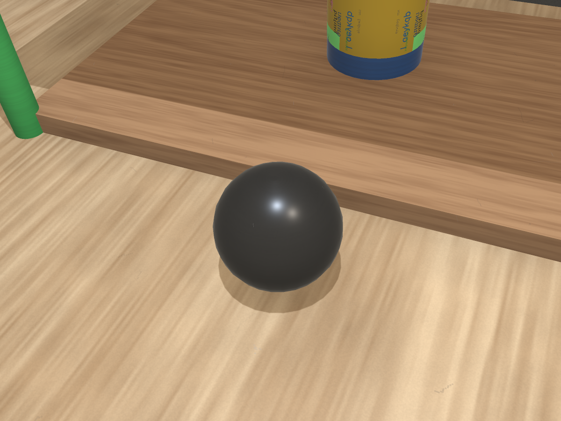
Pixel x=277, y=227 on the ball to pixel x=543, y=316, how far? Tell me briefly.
Estimated: 12.2 cm.
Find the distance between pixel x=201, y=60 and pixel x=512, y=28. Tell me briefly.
~21.3 cm
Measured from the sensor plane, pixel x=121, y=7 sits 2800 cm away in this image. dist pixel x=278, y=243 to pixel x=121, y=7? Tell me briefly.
roughly 33.9 cm
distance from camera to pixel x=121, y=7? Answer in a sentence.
About 47.5 cm, going by the photo. Is 2800 cm a typo?
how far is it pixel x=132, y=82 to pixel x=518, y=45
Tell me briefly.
Looks like 25.3 cm.
